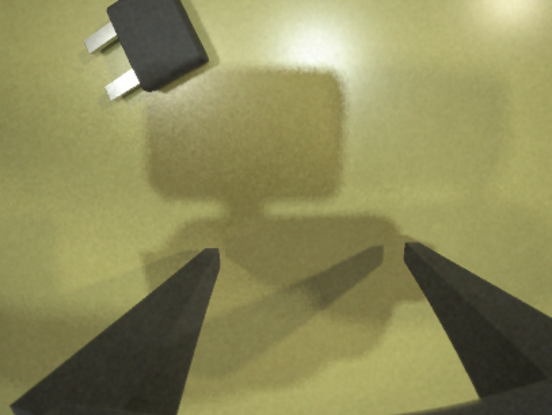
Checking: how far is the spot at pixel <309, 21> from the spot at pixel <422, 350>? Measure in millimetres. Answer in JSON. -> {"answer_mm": 167}
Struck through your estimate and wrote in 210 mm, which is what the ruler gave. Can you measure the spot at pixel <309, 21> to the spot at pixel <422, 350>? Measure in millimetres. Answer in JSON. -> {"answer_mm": 210}
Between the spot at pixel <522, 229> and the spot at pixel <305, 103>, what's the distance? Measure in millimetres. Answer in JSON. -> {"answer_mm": 153}
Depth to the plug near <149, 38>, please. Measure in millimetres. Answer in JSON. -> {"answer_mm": 137}
